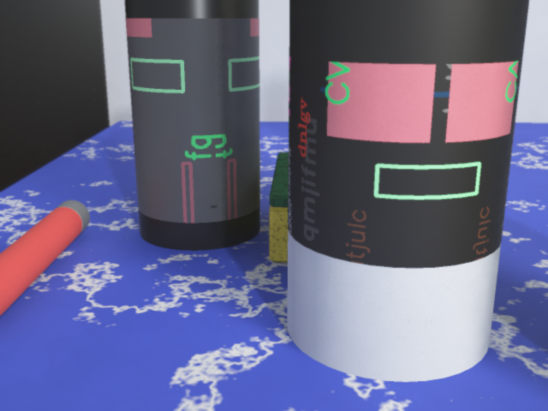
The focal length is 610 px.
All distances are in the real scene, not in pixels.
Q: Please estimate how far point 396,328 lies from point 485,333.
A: 3.8 centimeters.
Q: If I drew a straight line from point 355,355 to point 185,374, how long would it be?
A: 5.7 centimeters.
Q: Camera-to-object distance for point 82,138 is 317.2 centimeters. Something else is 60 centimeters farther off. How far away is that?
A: 377.2 centimeters.
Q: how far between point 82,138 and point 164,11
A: 305.2 centimeters.
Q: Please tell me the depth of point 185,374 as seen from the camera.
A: 20.4 centimeters.
